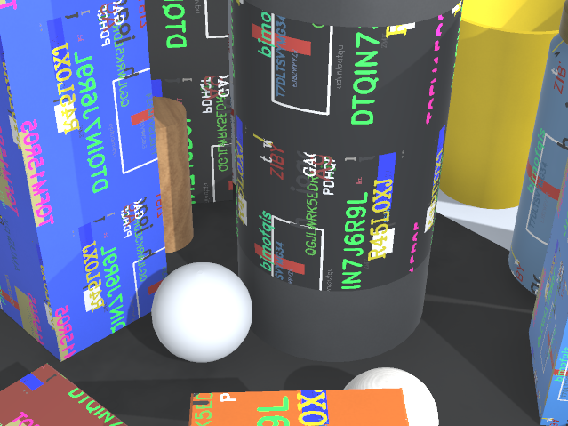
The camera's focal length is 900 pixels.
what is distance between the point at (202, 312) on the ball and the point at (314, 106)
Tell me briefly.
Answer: 3.9 inches or so.
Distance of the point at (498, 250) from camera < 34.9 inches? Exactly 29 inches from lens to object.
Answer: Yes.
